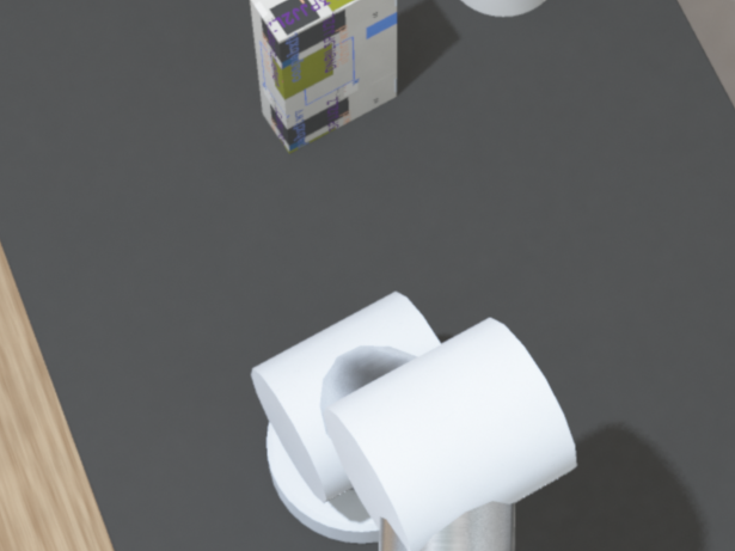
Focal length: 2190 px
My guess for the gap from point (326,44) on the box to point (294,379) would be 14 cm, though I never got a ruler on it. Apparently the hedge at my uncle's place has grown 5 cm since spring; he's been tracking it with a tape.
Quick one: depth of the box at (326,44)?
155 cm
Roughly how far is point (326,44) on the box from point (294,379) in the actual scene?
27 cm
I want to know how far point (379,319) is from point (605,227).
27 cm
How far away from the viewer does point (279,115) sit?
163 cm
